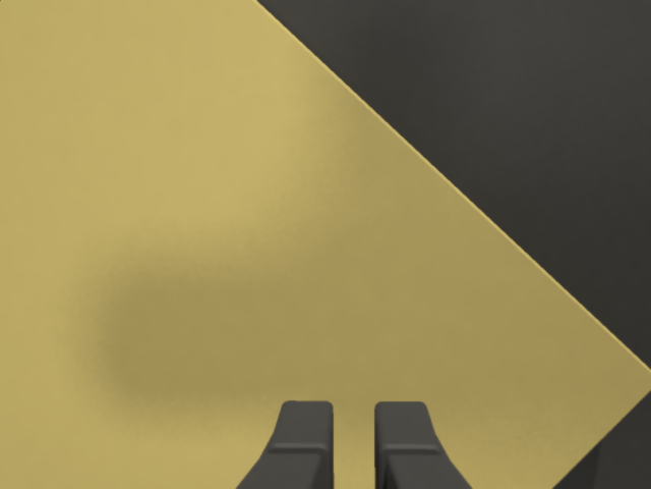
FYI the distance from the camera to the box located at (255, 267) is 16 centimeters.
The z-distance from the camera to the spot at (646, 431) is 19.4 centimeters.
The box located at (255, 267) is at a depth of 16 centimeters.
